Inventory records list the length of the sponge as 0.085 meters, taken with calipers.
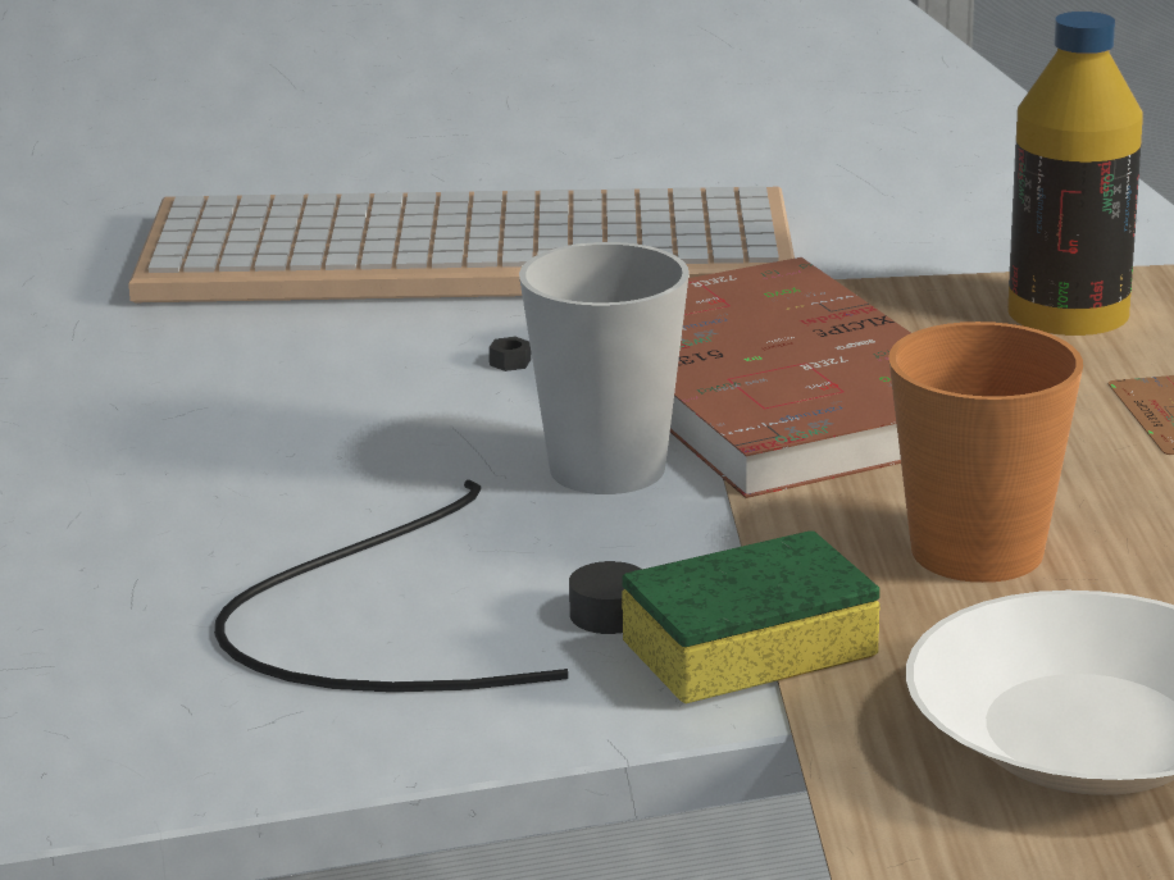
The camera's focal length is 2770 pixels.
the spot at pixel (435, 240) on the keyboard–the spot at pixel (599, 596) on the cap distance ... 0.339 meters
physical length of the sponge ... 0.085 meters
